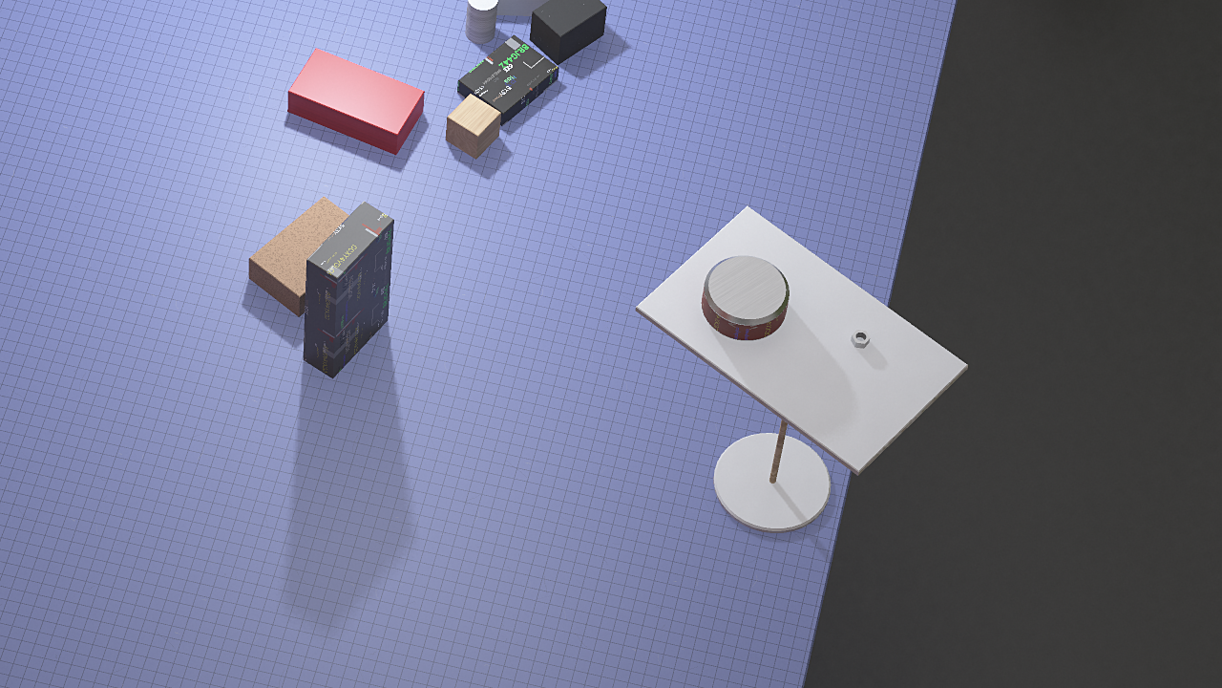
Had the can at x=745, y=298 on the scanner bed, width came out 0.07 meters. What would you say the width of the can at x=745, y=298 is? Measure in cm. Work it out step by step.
True span = 7.0 cm (your figure)
There's nothing to calculate: the width is 7.0 cm.
